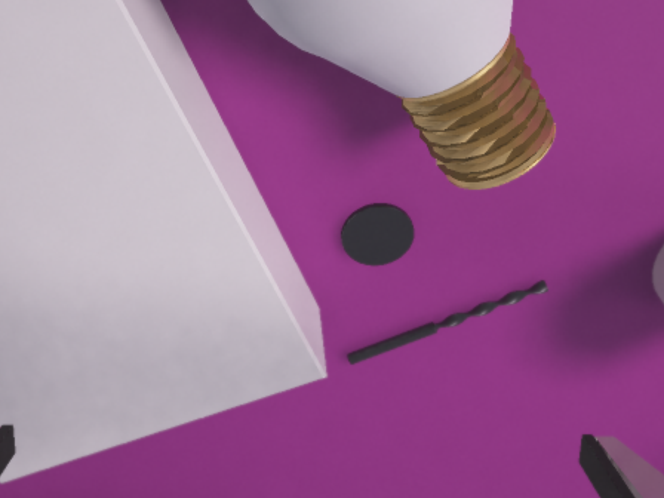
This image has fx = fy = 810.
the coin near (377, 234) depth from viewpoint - 214 mm
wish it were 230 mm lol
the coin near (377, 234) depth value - 214 mm
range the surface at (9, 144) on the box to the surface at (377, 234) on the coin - 96 mm
